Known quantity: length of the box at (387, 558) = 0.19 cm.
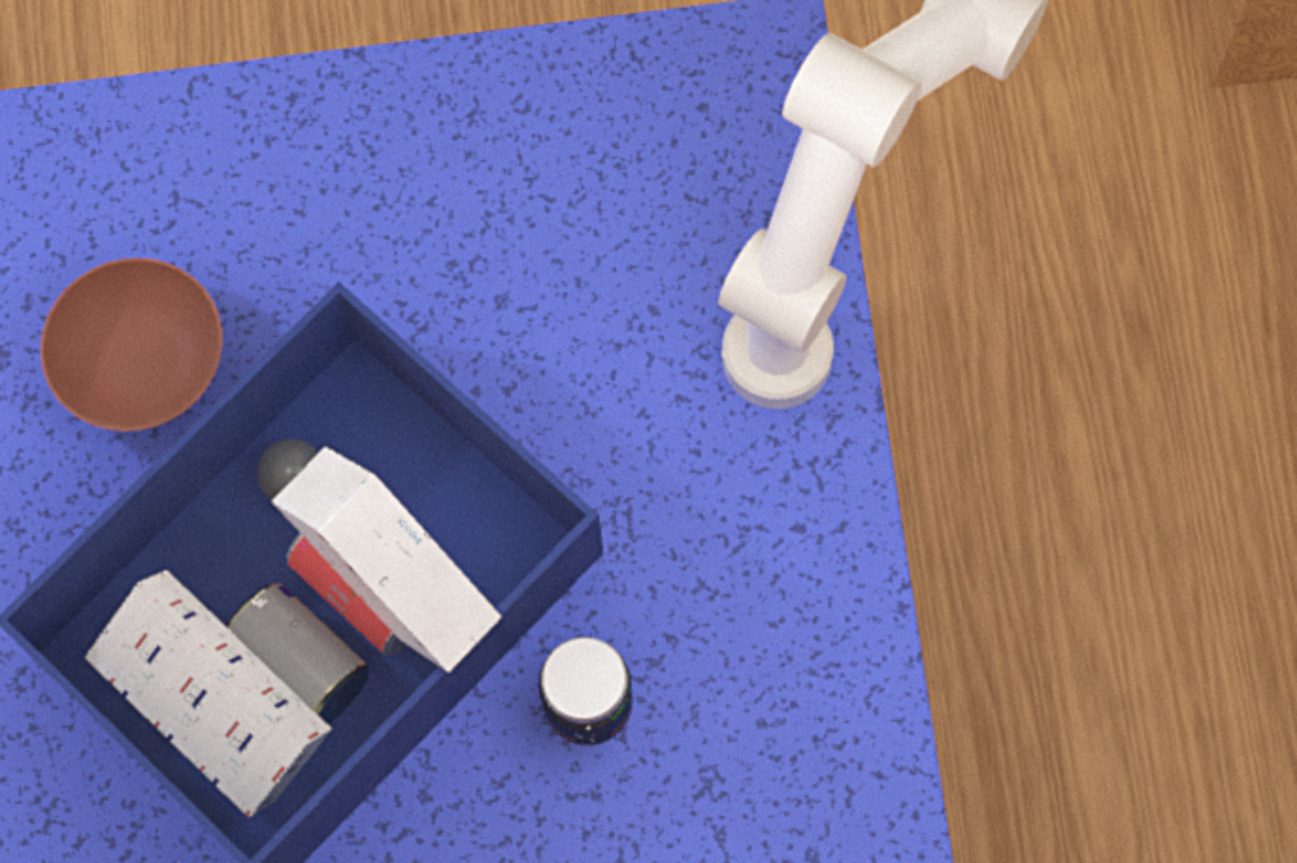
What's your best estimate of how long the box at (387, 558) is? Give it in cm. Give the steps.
0.19 cm can't be right, so I'll go by the picture.
Distance ~ 217.8 cm
Edges: (306, 470), (470, 647)
Apparent size = sqrt((470 - 306)**2 + (647 - 470)**2) = 241 px
Focal length ~ 2750 px
True size = distance * apparent size / focal length = 217.8 * 241 / 2750 = 19.1 cm
